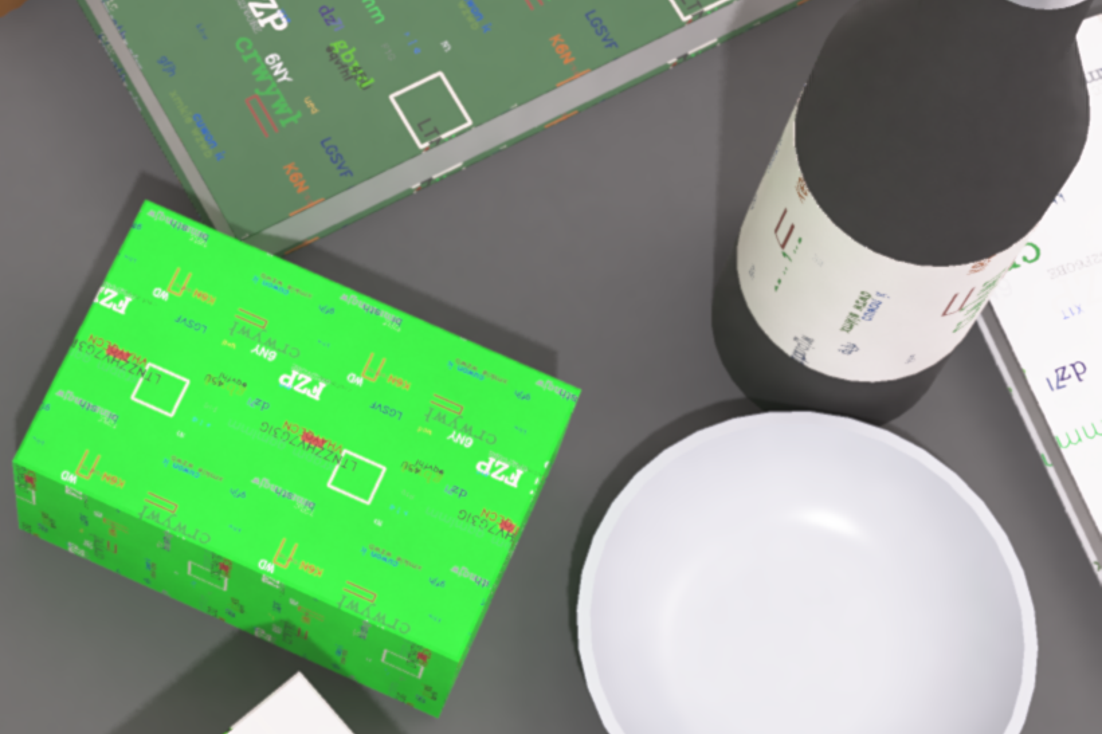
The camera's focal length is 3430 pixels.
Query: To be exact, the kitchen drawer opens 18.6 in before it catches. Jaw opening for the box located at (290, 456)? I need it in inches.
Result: My estimate is 4.5 in.
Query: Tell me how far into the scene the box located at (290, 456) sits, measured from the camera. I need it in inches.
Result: About 31.5 in.
